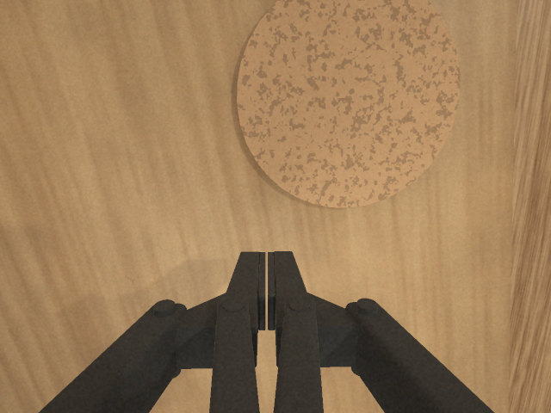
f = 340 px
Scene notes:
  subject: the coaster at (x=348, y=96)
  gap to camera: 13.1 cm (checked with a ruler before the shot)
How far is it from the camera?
13.1 cm
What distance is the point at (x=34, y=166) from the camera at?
13.4 cm
